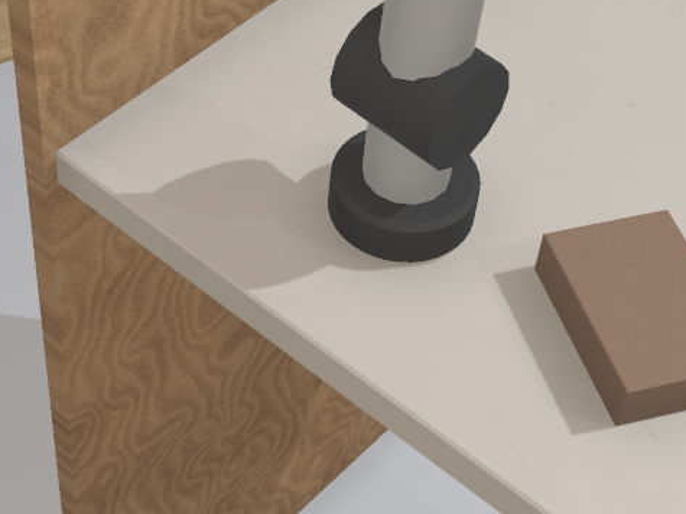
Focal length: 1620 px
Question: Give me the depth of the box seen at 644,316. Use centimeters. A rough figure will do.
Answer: around 93cm

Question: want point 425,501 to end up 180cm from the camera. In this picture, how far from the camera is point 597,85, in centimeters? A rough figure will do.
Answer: around 111cm

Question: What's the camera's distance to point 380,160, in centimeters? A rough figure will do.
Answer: around 96cm

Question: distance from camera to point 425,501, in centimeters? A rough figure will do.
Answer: around 179cm

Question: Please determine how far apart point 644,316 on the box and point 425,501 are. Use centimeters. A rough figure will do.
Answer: around 89cm

